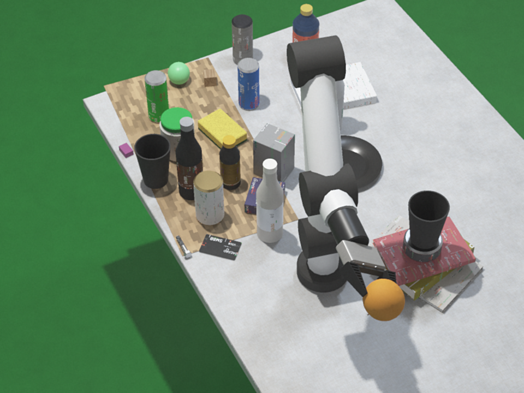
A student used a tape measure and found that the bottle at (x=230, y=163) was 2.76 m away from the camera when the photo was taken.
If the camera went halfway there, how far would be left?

1.38 m

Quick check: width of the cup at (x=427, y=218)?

About 0.08 m

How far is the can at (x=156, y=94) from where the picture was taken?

About 2.9 m

